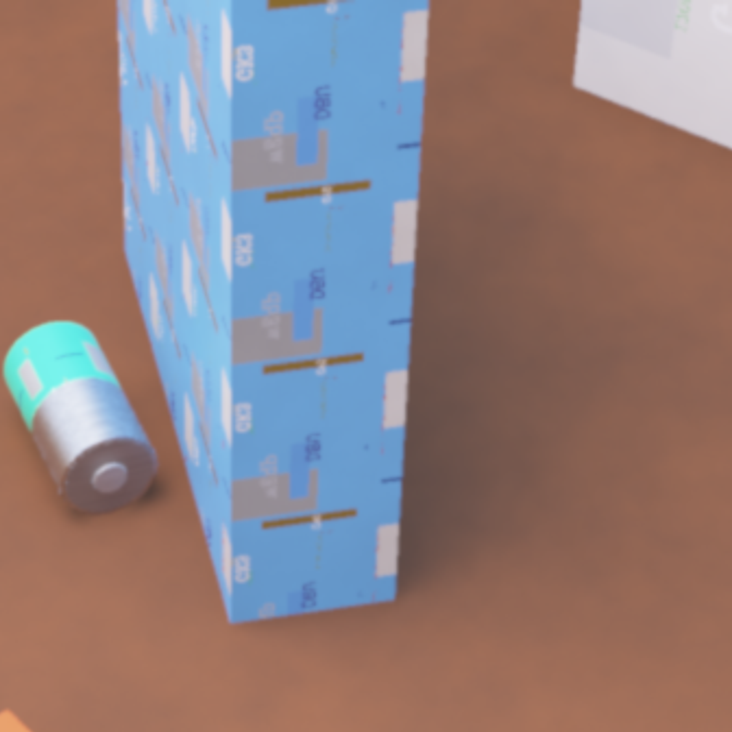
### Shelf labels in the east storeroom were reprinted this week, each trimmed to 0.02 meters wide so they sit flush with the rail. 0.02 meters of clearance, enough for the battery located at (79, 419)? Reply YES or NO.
NO.

